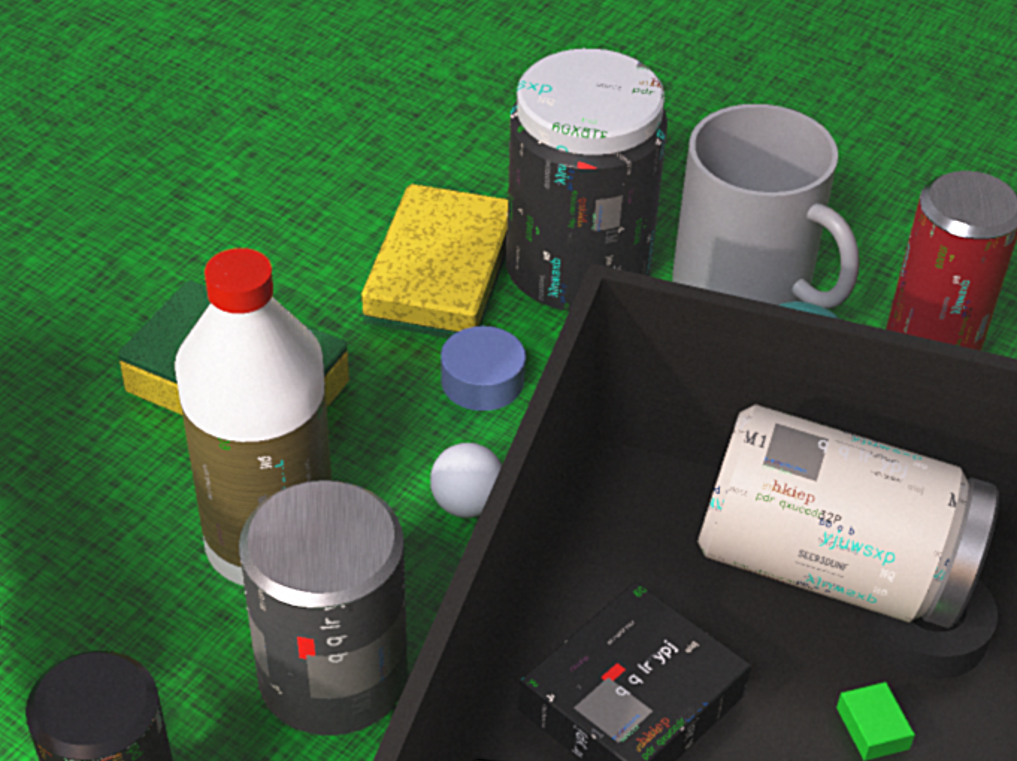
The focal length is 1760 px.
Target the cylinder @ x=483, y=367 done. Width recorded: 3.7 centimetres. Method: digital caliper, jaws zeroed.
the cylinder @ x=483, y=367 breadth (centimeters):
3.7
